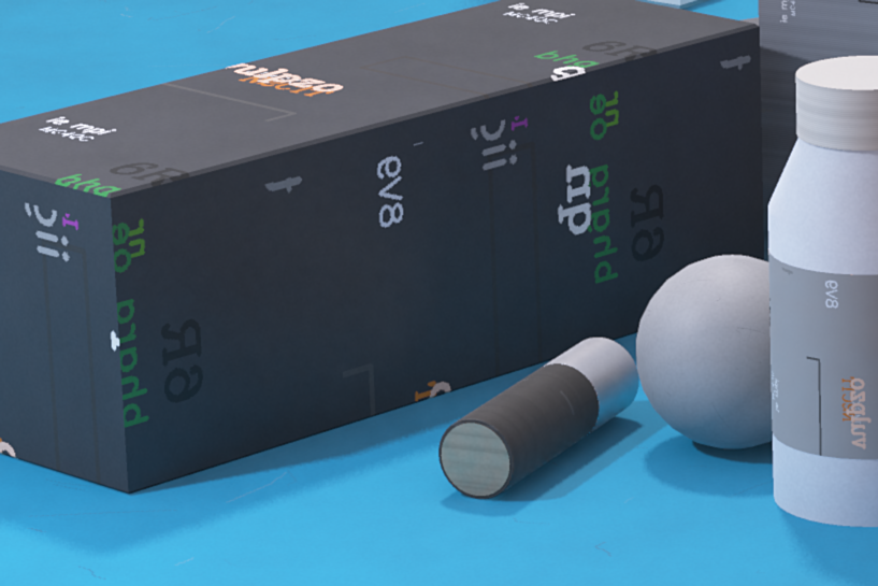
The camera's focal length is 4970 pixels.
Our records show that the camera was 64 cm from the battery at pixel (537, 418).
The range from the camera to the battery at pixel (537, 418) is 64 cm.
